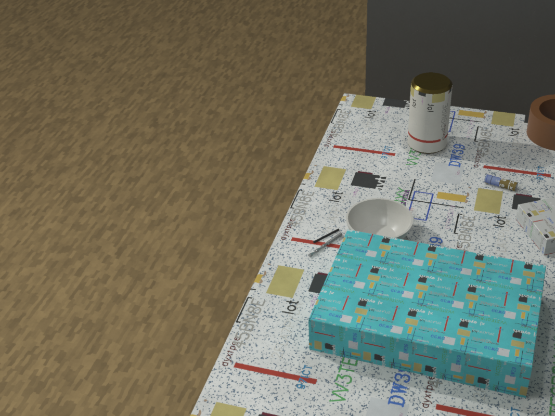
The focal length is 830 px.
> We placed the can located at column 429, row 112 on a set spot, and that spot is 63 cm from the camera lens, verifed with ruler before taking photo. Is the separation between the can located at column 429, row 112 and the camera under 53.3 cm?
No
